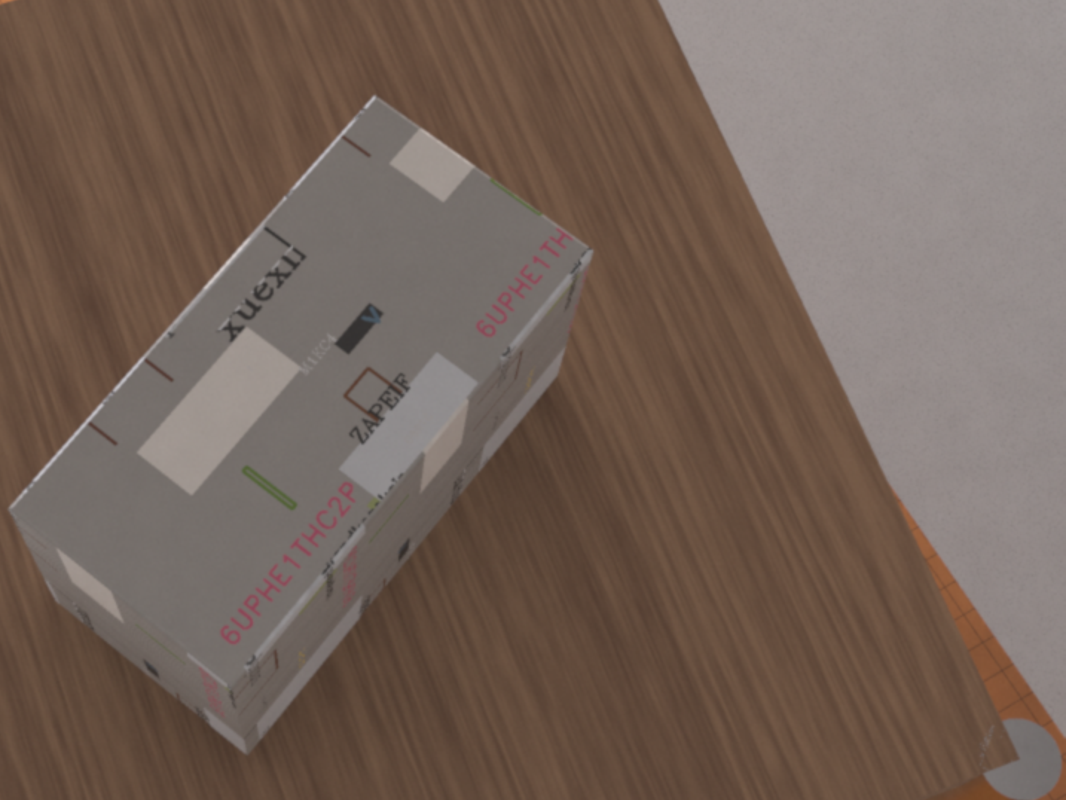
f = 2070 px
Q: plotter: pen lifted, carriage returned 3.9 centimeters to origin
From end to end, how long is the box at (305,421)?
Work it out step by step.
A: Depth ≈ 47.3 cm
Endpoints: (115, 647), (495, 181)
Span in the image = √((495 - 115)² + (647 - 181)²) = 601 px
Physical span = depth × span in the image / focal length = 47.3 × 601 / 2070 = 13.7 cm
